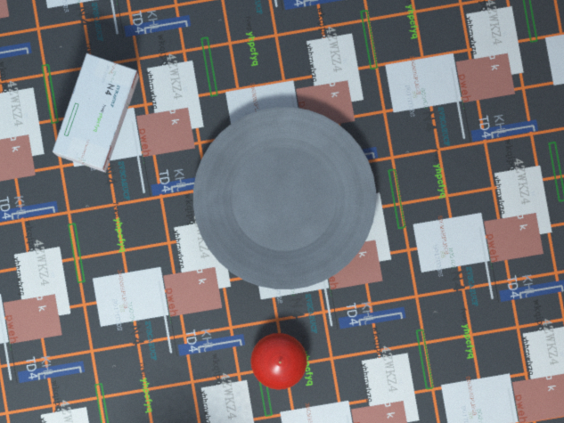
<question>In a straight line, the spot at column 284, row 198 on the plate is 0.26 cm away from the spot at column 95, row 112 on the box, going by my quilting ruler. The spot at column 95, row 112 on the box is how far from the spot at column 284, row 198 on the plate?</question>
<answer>It looks closer to 0.26 m, so I'd double-check that 0.26 cm.</answer>
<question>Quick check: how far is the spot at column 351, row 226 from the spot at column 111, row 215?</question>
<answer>0.29 m</answer>
